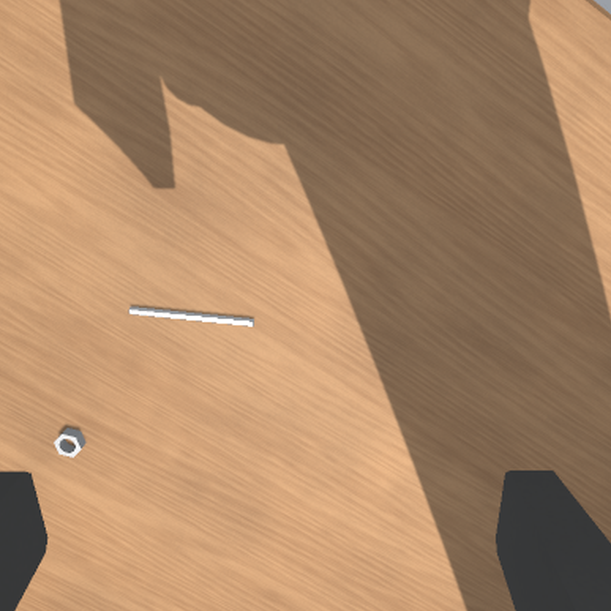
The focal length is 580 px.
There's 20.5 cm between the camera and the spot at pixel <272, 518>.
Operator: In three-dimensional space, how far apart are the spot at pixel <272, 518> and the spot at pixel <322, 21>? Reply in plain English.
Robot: Straight-line distance, the spot at pixel <272, 518> to the spot at pixel <322, 21>: 15.9 cm.
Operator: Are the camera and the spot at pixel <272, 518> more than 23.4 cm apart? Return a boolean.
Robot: false
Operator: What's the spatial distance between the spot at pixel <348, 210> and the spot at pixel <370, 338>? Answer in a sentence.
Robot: A string stretched from the spot at pixel <348, 210> to the spot at pixel <370, 338> would measure 4 cm.
